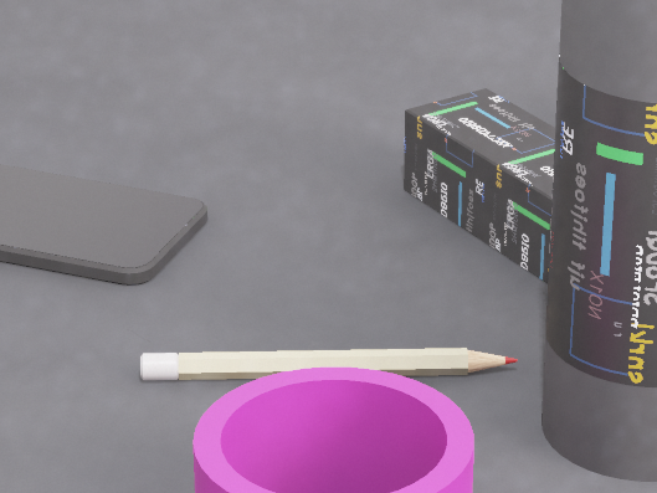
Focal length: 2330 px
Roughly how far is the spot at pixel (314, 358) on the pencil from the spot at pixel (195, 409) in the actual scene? ~5.1cm
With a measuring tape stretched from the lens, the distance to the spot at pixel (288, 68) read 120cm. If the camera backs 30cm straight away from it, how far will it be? 150cm
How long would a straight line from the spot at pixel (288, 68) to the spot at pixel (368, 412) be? ~39.9cm
